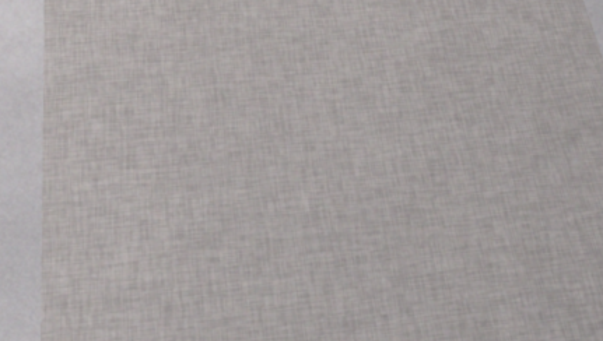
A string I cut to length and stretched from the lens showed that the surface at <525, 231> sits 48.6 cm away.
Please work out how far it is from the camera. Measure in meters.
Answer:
0.486 m.
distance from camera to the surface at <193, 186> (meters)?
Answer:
0.491 m.
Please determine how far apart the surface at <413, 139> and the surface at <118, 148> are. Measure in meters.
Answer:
0.192 m.
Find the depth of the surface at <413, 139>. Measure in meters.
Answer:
0.513 m.
